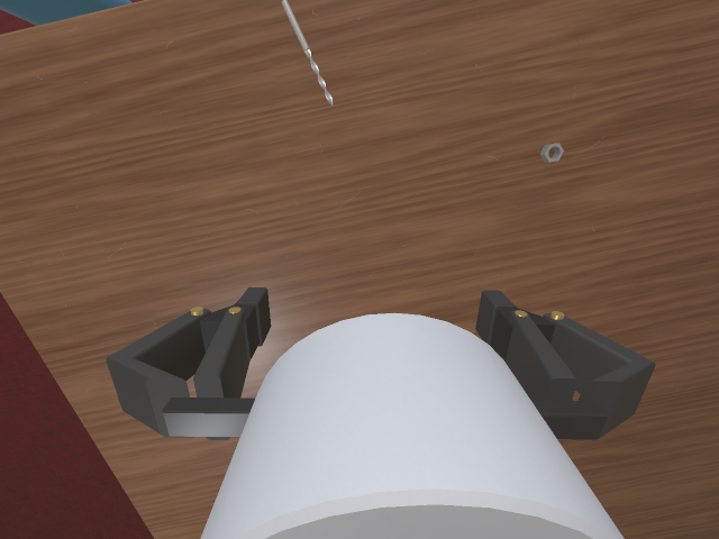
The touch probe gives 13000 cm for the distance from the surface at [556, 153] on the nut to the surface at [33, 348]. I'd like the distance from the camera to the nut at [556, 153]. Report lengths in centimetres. 24.8 cm.
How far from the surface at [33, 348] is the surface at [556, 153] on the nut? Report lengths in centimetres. About 144.7 cm, going by the photo. Is 13000 cm a typo?
